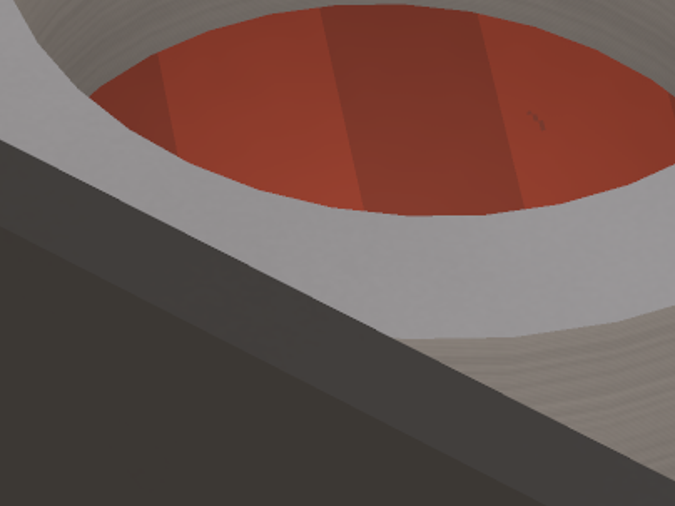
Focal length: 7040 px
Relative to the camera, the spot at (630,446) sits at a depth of 60.9 cm.
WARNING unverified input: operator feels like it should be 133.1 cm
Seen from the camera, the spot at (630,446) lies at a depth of 60.9 cm.
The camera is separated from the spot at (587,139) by 67.9 cm.
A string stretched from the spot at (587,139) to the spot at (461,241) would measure 7.9 cm.
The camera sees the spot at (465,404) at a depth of 49.1 cm.
